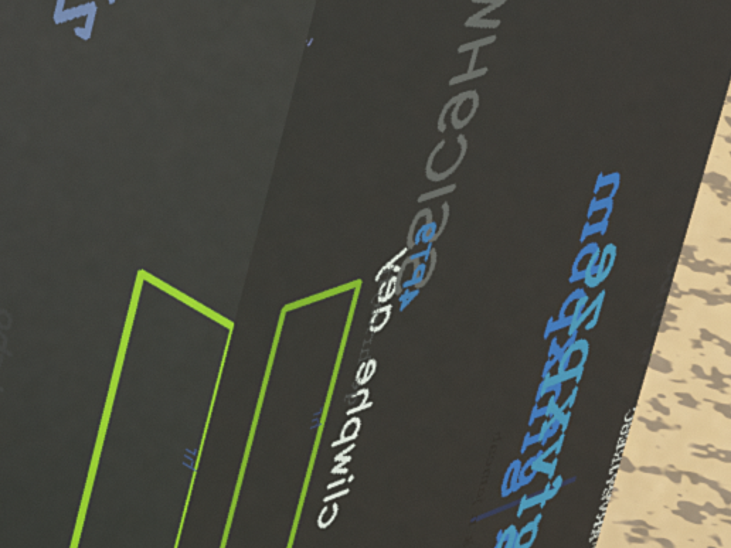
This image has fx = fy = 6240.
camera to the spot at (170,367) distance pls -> 18.1in.
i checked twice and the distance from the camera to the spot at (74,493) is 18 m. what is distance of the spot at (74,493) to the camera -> 18 m can't be right. It looks like about 18.4in.
